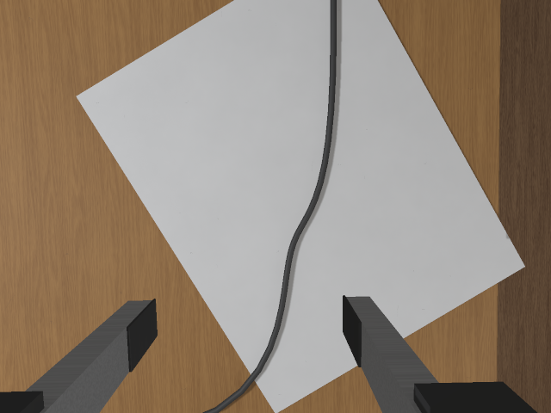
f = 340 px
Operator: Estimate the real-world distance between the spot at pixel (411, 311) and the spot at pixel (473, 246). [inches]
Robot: 3.9 inches
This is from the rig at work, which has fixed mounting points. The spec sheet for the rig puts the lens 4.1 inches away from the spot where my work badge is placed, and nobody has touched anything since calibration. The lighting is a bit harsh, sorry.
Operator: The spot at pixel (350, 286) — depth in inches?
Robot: 14.9 inches
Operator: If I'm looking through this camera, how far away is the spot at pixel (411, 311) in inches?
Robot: 15.1 inches
